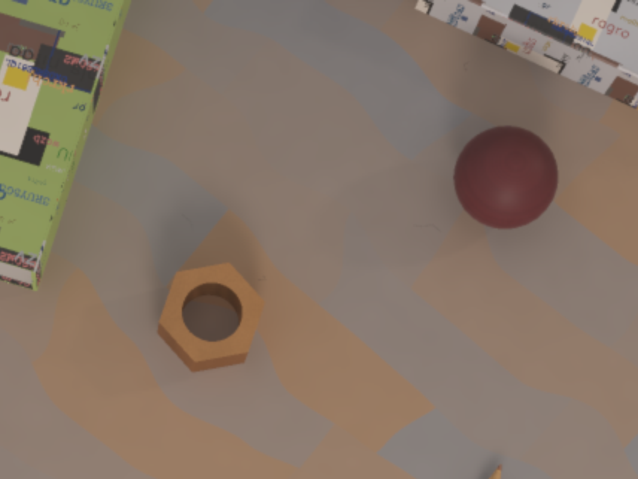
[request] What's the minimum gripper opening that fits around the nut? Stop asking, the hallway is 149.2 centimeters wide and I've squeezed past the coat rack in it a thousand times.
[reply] 3.8 centimeters
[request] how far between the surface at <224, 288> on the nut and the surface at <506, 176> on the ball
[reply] 12.3 centimeters
